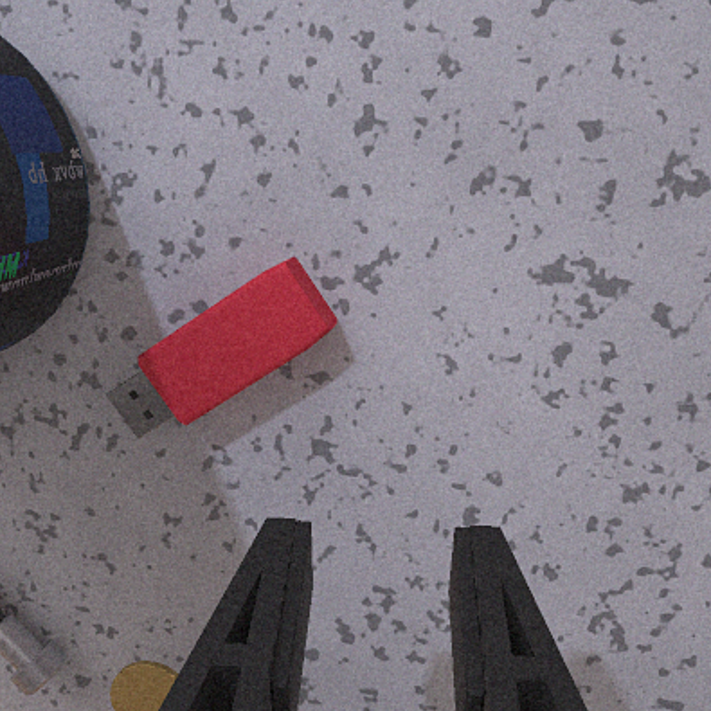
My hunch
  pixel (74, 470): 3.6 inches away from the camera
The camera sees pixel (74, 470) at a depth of 7.5 inches.
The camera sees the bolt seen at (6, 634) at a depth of 7.7 inches.
